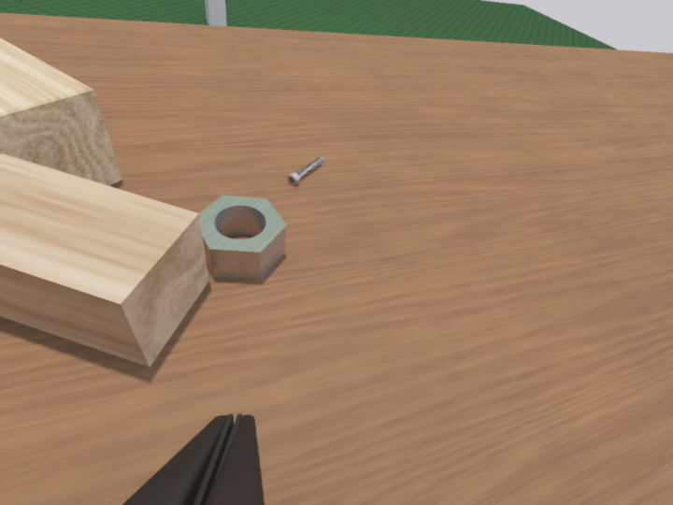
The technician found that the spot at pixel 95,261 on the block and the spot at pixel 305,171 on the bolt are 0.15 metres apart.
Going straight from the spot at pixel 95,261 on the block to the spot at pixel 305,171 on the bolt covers 0.15 metres.
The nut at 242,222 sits 0.2 metres from the camera.
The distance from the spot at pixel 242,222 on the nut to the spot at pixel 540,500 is 0.18 metres.
